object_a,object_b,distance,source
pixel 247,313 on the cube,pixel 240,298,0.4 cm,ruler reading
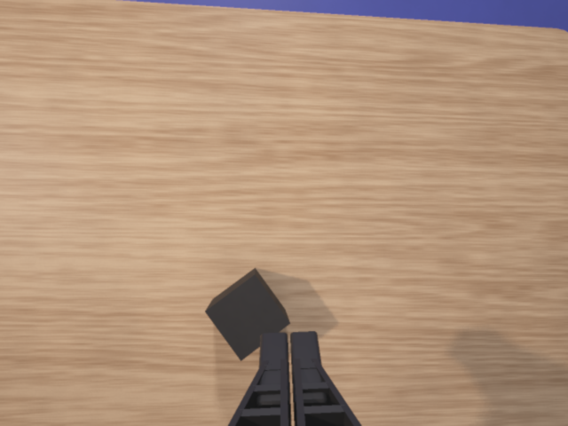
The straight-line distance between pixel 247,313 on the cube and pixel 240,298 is 0.4 cm.
